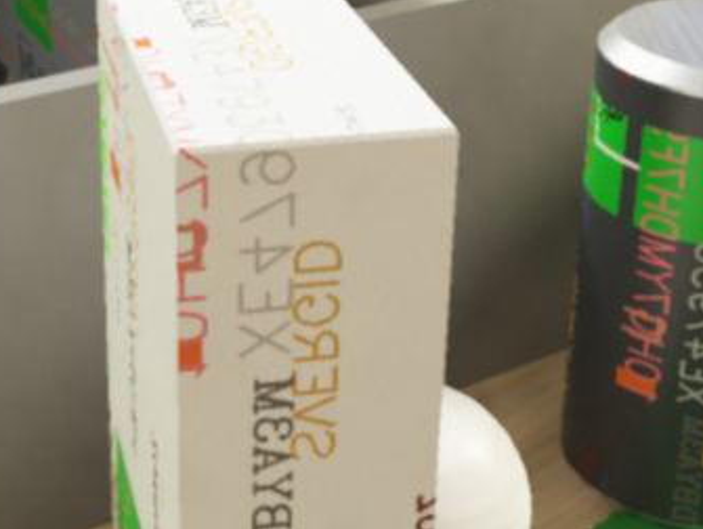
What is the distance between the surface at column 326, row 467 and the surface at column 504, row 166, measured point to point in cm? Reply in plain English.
My estimate is 21.8 cm.

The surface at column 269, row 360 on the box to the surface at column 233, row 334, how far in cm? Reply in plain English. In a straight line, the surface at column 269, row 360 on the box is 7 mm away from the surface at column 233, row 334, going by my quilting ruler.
I get 0.7 cm.

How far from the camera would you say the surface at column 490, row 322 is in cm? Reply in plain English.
It's 46.6 cm away.

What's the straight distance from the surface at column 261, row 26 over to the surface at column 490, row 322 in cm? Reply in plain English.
22.2 cm

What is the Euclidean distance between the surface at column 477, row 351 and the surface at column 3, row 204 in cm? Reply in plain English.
It comes to 16.8 cm.

